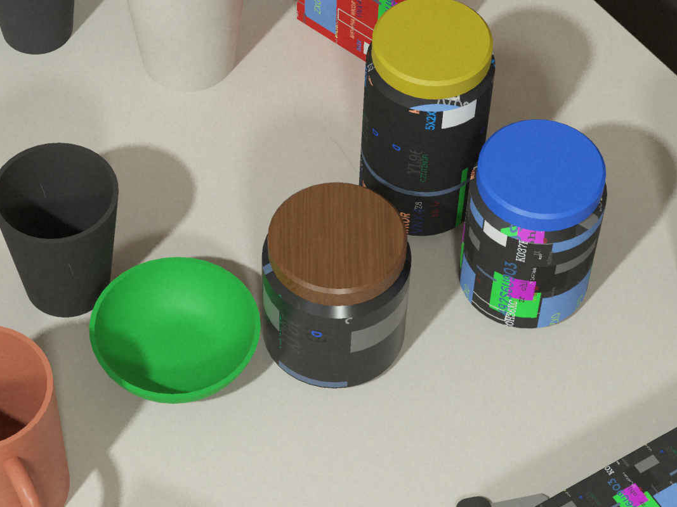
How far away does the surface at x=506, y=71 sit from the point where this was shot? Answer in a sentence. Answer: The distance between the lens and the surface at x=506, y=71 is 1264 mm.
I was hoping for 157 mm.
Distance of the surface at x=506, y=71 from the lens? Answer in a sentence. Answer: The distance between the lens and the surface at x=506, y=71 is 1264 mm.
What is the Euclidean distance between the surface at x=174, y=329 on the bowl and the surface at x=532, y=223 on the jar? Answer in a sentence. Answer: From the surface at x=174, y=329 on the bowl to the surface at x=532, y=223 on the jar it is 220 mm.
